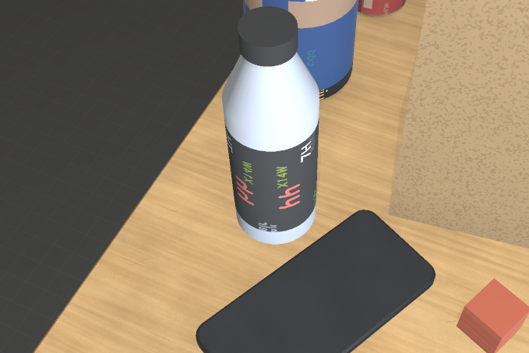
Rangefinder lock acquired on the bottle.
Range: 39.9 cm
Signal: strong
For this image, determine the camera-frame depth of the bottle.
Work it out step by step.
Distance = 39.9 cm (your figure)
There's nothing to calculate: the depth is 39.9 cm.
